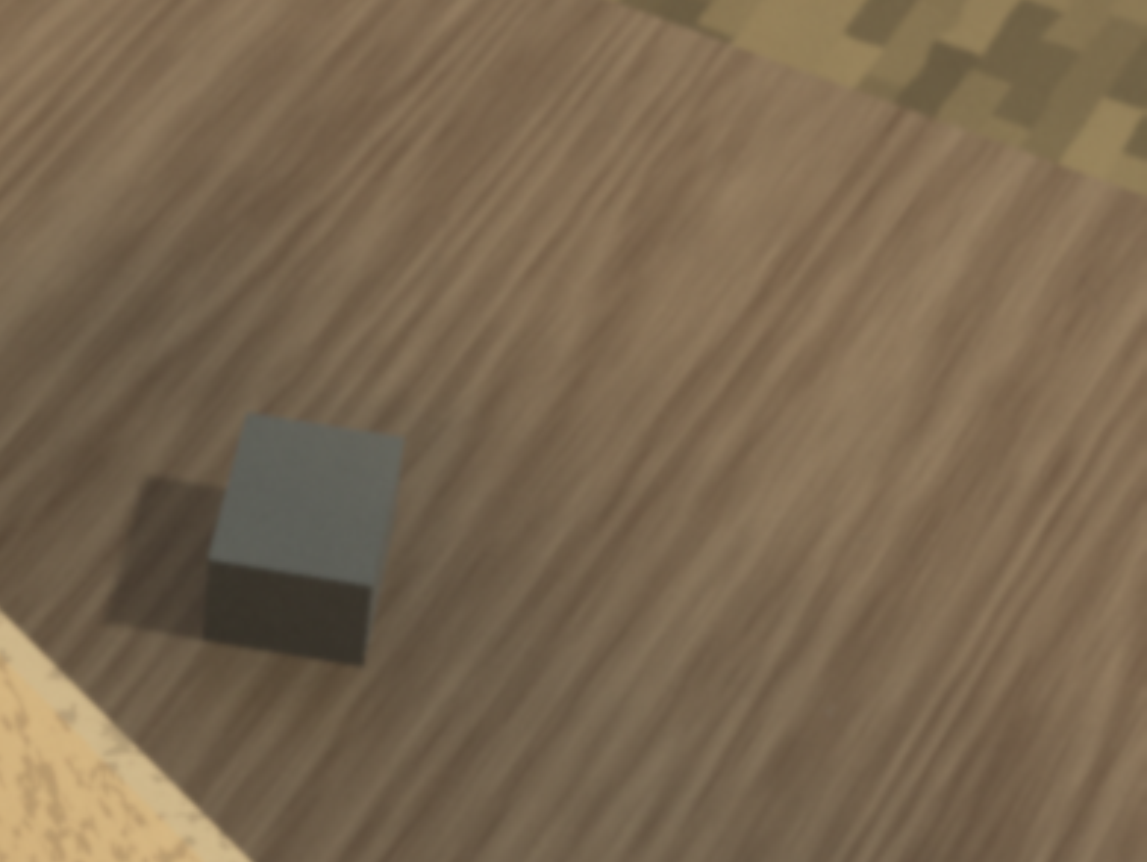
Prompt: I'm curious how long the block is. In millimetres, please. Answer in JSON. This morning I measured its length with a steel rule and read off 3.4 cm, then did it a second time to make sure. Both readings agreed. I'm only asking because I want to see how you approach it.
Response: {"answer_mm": 34}

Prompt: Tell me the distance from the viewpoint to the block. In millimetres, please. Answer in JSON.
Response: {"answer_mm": 538}

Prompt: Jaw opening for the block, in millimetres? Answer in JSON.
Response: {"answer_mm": 24}

